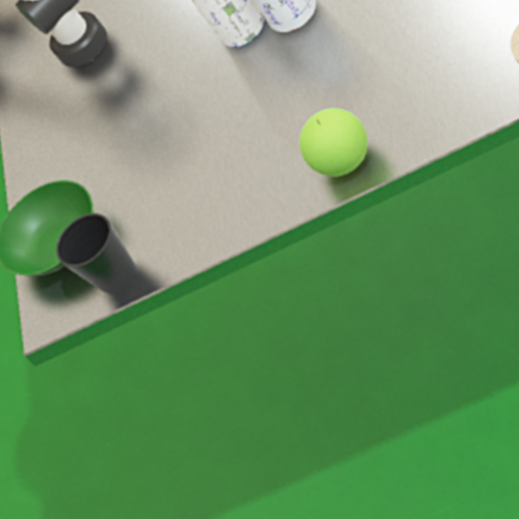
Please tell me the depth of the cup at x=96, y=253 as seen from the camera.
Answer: around 2.35 m
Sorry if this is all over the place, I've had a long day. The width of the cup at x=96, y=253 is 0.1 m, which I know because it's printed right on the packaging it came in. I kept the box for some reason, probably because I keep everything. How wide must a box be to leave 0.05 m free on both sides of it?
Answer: 0.2 m
